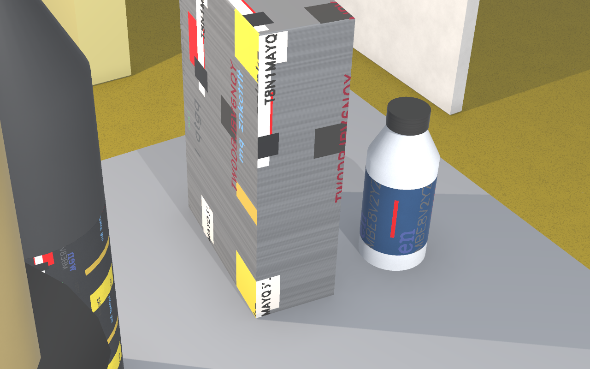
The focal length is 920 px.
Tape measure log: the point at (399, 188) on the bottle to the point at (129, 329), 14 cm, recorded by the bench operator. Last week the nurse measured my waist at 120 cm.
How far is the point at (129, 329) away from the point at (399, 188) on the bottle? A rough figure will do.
14 cm.
